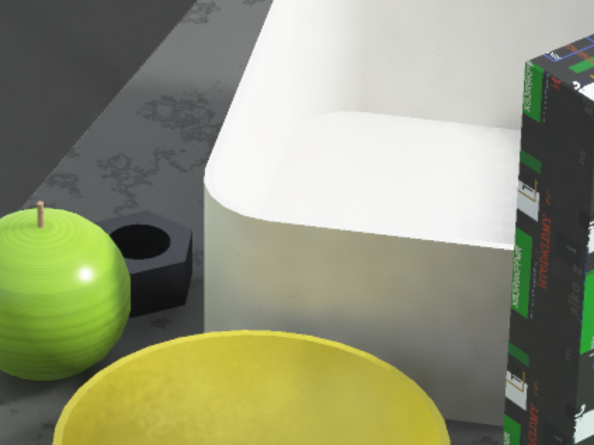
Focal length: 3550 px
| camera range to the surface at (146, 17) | 3307 mm. |
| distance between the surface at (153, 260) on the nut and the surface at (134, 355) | 87 mm. |
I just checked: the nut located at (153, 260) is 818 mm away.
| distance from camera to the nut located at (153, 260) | 818 mm. |
